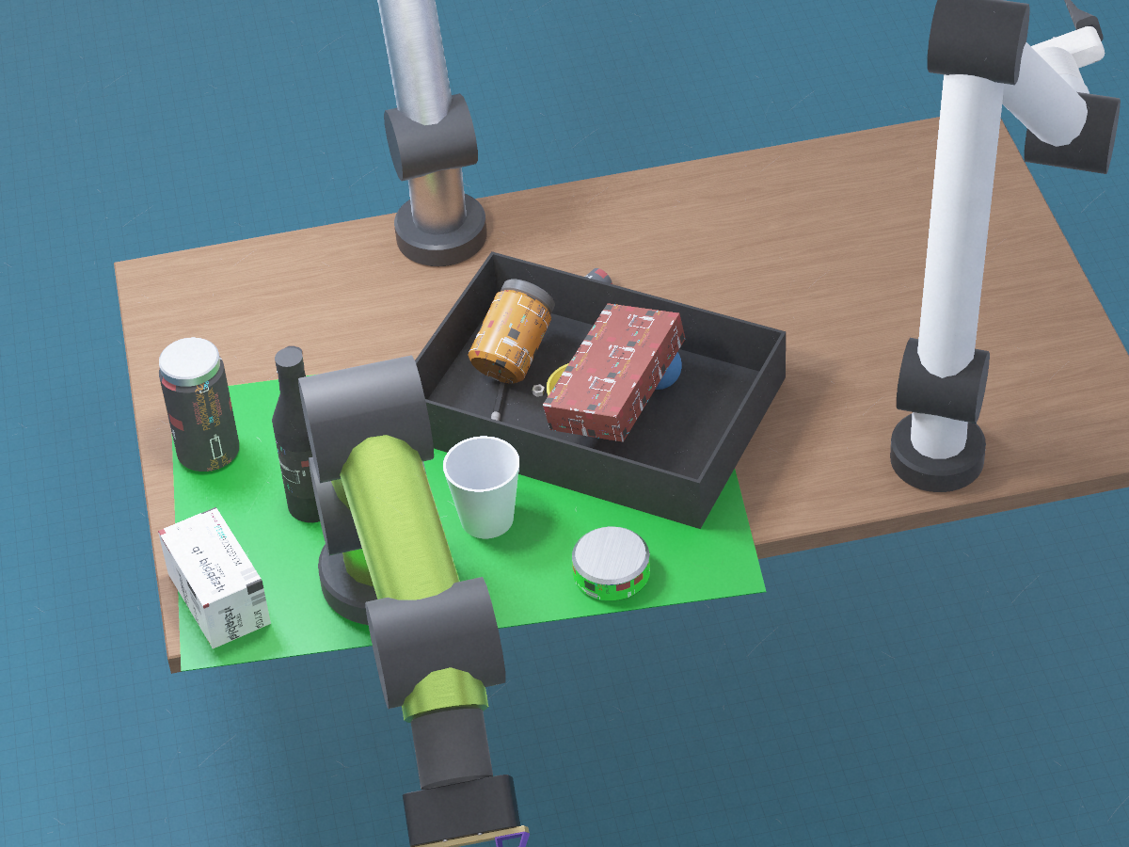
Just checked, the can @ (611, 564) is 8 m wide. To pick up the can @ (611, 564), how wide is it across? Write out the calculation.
8 m can't be right, so I'll go by the picture.
Depth: about 280.5 cm
Endpoints: (572, 563), (649, 563)
Size in the image = 649 - 572 = 77 px
Focal length: about 2580 px
Real size = depth * size in the image / focal length = 280.5 * 77 / 2580 = 8.4 cm
